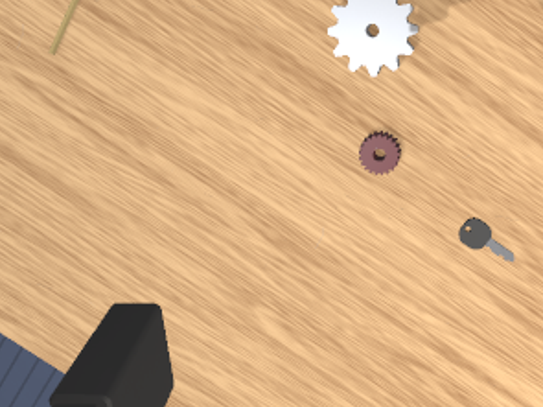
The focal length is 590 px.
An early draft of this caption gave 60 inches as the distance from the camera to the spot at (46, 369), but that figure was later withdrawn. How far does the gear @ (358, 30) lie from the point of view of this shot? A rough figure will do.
13 inches.

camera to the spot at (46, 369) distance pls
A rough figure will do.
58 inches.

